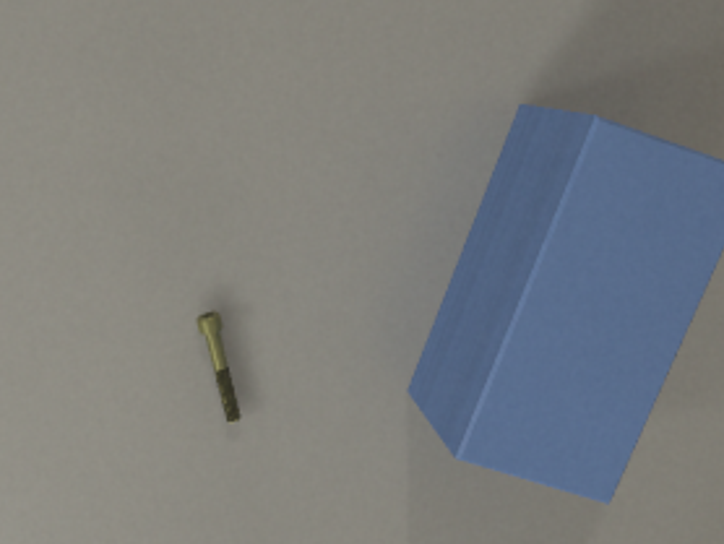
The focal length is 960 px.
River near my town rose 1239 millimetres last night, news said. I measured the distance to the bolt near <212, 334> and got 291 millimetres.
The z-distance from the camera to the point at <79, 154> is 276 millimetres.
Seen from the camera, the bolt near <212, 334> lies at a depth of 291 millimetres.
